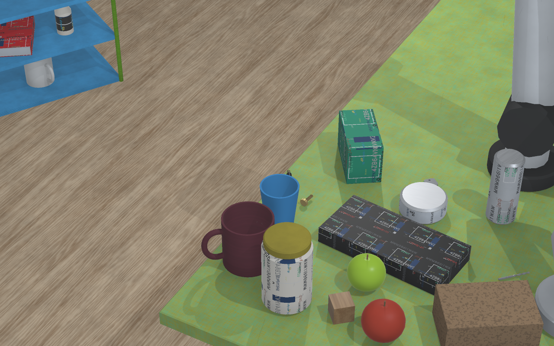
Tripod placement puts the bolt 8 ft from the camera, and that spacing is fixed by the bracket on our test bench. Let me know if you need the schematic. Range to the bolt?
8 ft
